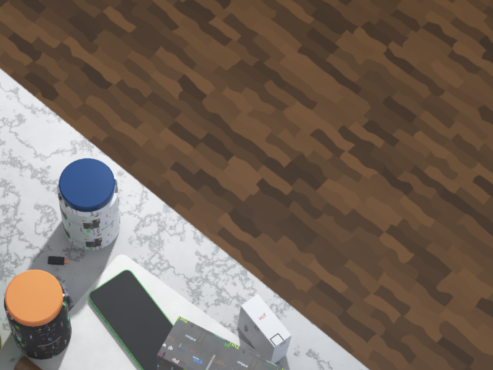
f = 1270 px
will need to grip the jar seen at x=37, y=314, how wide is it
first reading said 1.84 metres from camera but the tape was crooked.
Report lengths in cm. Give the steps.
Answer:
Depth ≈ 169.3 cm
Edges: (8, 320), (67, 308)
Apparent size = √((67 − 8)² + (320 − 308)²) = 60 px
True size = depth × apparent size / focal length = 169.3 × 60 / 1270 = 8.0 cm
